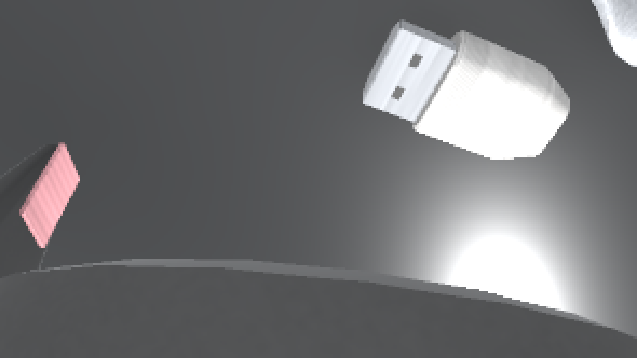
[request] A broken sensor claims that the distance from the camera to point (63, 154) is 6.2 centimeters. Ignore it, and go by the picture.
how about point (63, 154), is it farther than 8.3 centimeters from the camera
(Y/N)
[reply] Y
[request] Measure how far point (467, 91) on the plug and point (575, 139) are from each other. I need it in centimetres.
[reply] 2.7 centimeters
